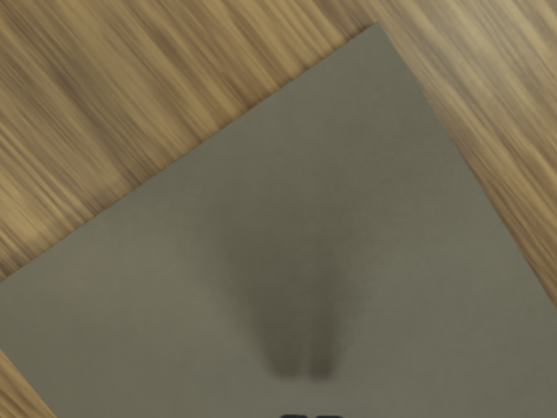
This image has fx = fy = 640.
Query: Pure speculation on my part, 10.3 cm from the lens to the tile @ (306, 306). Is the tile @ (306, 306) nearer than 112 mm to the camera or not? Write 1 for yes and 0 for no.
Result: 0
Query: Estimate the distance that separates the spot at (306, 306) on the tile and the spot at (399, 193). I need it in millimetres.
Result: 30
